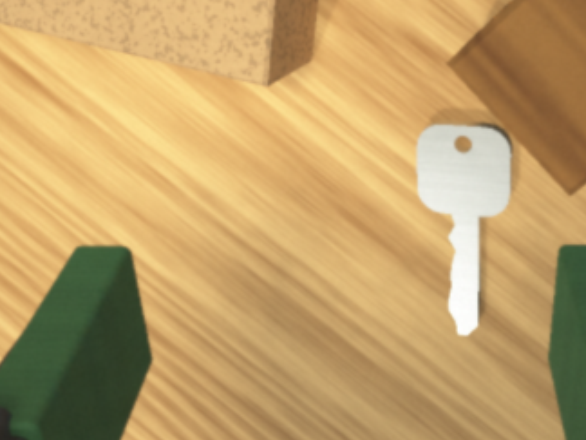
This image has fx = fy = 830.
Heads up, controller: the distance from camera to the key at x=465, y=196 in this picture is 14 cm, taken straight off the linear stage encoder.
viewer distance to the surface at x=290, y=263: 16.3 cm
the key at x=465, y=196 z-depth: 14 cm
